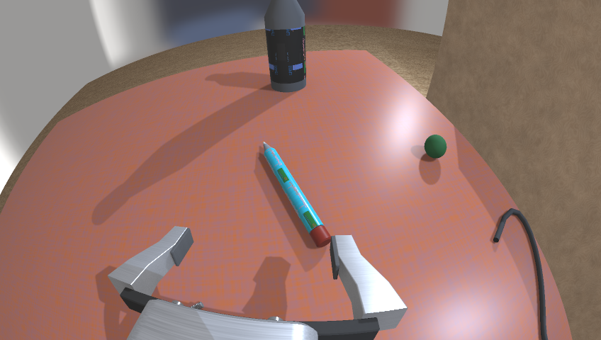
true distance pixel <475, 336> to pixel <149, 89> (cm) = 64
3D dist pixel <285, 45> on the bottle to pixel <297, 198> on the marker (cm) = 21
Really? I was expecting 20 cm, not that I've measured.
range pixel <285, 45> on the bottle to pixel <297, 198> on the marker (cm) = 21
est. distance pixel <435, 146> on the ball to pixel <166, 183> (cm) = 29
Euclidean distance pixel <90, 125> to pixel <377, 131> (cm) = 56
